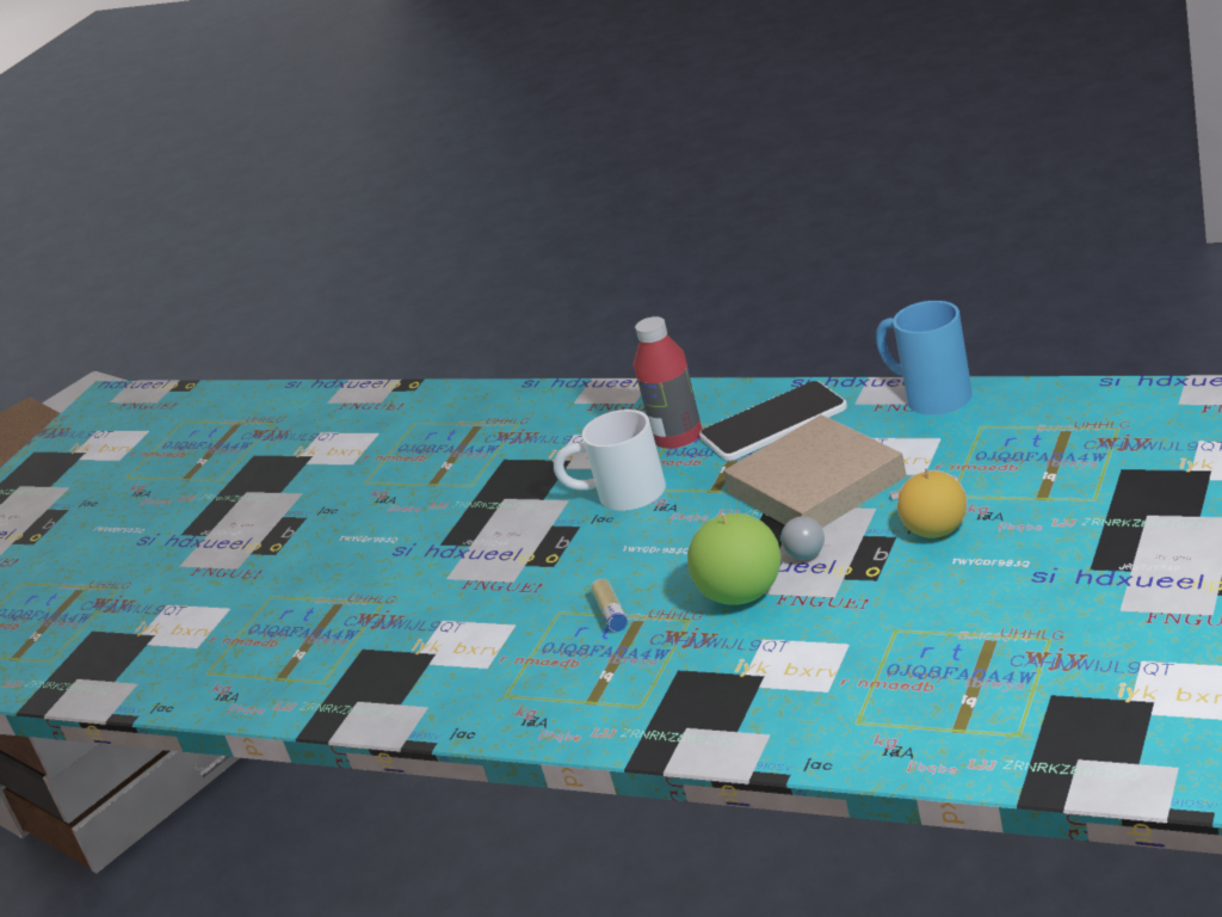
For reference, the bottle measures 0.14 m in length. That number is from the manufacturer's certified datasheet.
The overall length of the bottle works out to 0.14 m.
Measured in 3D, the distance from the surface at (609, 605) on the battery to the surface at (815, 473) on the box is 0.24 m.
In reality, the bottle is 0.05 m wide.
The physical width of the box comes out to 0.13 m.
